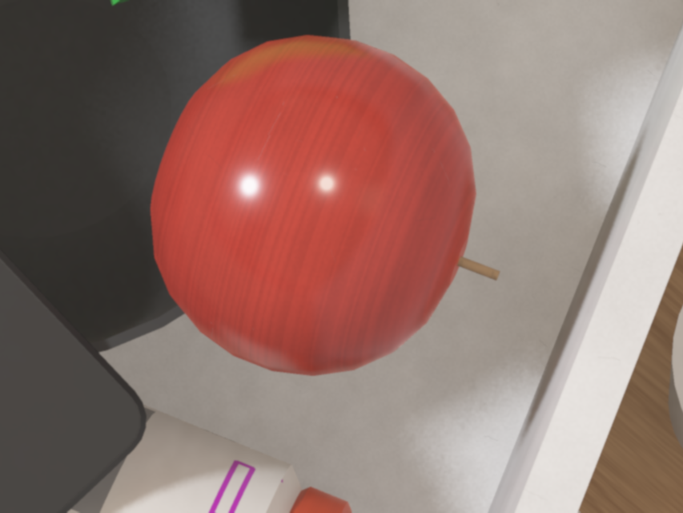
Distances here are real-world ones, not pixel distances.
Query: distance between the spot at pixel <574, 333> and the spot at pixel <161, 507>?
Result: 124 mm
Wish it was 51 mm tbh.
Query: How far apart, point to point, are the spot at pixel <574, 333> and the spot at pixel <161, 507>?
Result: 124 mm
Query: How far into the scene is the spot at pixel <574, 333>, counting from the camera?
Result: 665 mm
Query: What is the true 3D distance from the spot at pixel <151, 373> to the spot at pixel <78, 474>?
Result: 107 mm
